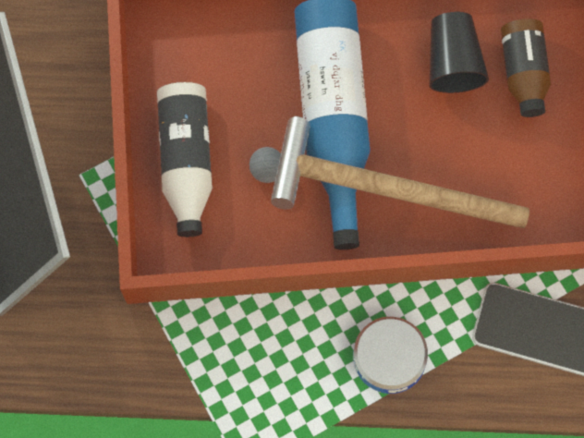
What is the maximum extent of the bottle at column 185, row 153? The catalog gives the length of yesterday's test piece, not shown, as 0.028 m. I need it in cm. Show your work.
Distance ≈ 193.3 cm
Edges: (180, 82), (189, 236)
Size in the image = √((189 - 180)² + (236 - 82)²) = 154 px
Focal length ≈ 1640 px
Real size = distance · size in the image / focal length = 193.3 · 154 / 1640 = 18.2 cm
